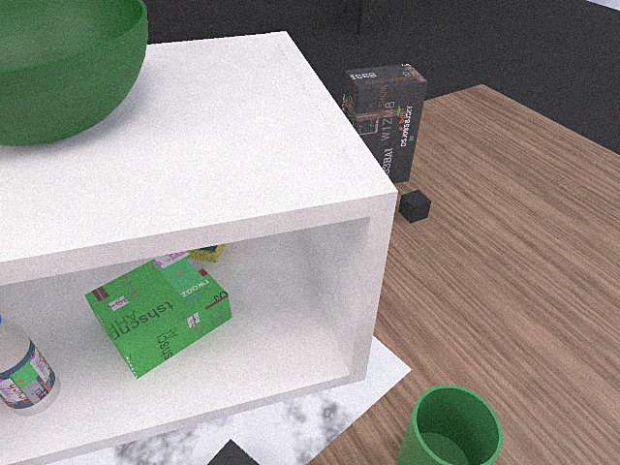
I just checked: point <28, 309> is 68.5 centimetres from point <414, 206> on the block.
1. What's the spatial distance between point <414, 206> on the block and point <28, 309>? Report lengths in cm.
68.5
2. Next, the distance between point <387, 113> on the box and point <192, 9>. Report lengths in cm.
392.8
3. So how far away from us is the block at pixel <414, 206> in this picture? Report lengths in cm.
87.9
